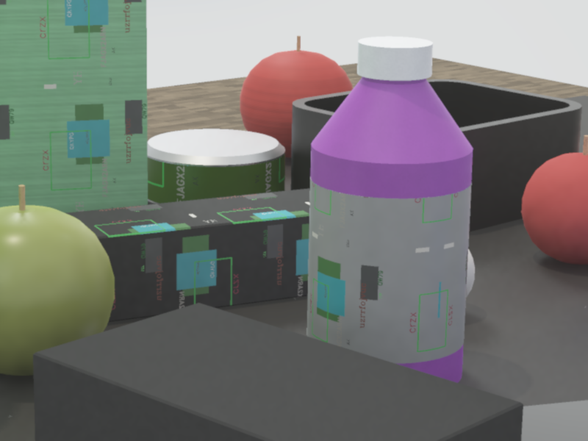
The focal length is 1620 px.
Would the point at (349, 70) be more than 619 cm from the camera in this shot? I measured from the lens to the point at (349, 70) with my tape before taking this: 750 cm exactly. Yes
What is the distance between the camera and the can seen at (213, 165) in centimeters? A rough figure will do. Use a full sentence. The camera is separated from the can seen at (213, 165) by 102 cm.
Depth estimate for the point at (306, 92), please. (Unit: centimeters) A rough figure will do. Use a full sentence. The depth of the point at (306, 92) is 115 cm.
